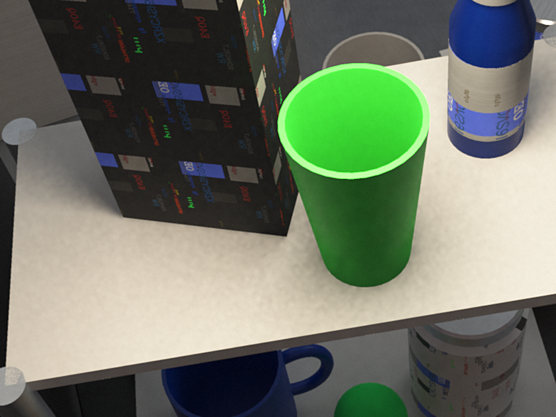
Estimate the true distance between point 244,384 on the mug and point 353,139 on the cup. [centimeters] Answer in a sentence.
The direct distance between point 244,384 on the mug and point 353,139 on the cup works out to 36.4 cm.

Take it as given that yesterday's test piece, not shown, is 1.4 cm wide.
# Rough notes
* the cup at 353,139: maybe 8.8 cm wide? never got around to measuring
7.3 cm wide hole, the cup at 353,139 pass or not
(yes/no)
yes

